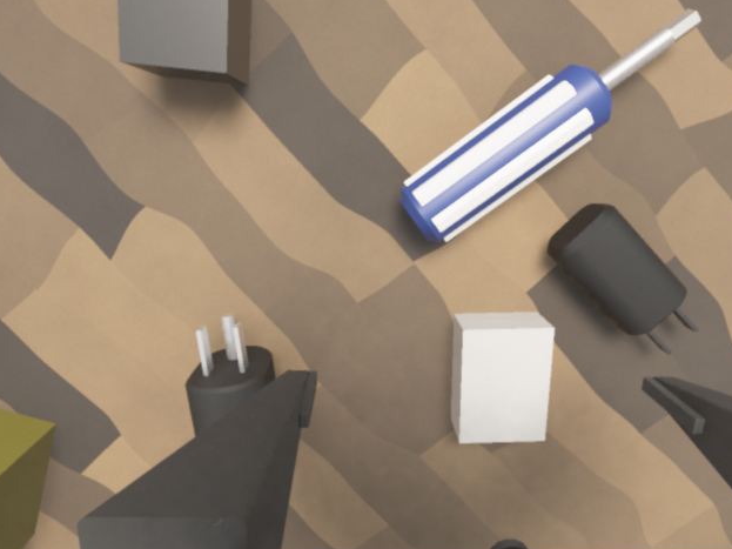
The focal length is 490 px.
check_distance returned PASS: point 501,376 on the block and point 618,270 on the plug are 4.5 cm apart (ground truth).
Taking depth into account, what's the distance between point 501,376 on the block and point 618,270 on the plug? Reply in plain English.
Point 501,376 on the block and point 618,270 on the plug are 4.5 cm apart.
